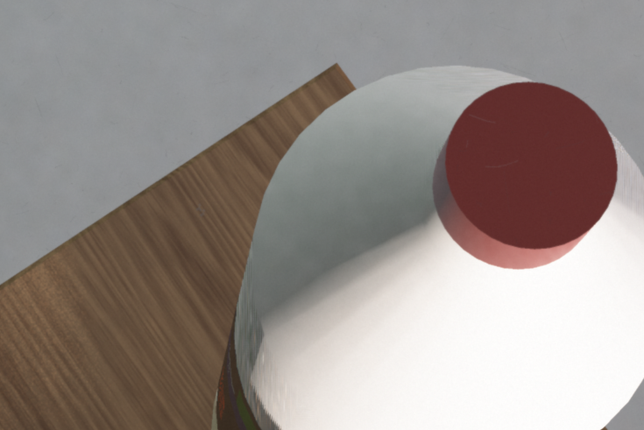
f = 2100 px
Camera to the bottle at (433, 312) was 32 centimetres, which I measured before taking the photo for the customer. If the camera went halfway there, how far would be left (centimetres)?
16 centimetres
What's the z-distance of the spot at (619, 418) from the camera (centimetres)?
122.9 centimetres
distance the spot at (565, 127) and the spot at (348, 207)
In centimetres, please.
4.7 centimetres
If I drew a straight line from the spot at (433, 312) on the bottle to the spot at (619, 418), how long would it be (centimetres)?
92.8 centimetres
